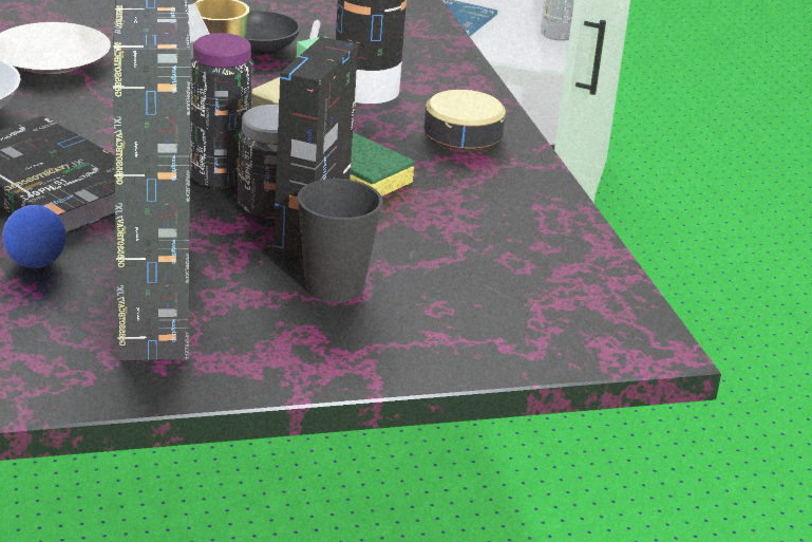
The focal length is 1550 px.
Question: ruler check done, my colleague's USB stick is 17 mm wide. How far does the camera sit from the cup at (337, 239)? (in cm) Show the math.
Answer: Real span ≈ 6.3 cm
Endpoints: (301, 240), (374, 240)
Span in the image = 374 − 301 = 73 px
Distance from the camera = focal length × real span / span in the image = 1550 × 6.3 / 73 = 133.8 cm
